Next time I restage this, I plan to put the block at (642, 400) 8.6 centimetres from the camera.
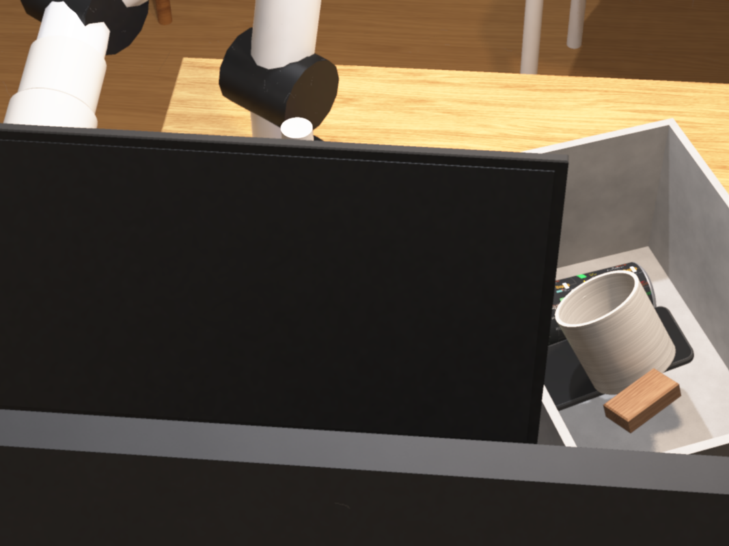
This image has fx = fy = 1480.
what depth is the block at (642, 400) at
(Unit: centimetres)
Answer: Roughly 124.8 centimetres from the viewpoint.
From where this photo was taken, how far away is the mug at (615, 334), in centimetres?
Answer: Approximately 126.5 centimetres.
